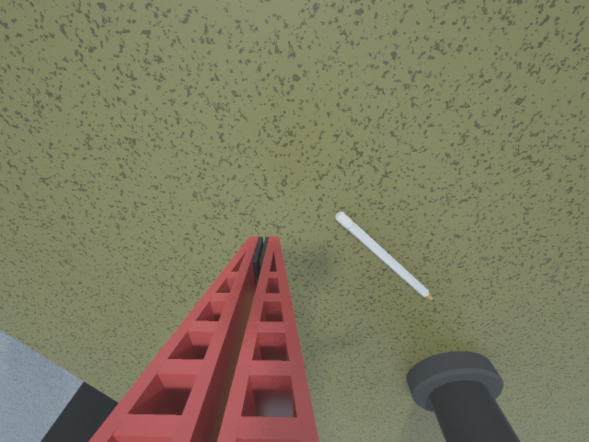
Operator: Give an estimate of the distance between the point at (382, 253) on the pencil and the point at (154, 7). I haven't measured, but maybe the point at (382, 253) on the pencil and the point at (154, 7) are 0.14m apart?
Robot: Around 0.193m.
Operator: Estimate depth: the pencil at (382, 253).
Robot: Around 0.179m.
